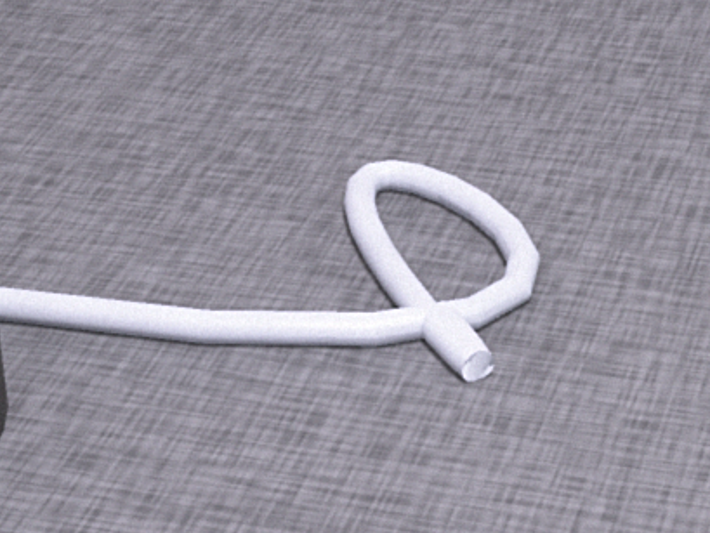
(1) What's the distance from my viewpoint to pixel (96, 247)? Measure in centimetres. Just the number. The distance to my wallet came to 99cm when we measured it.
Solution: 52
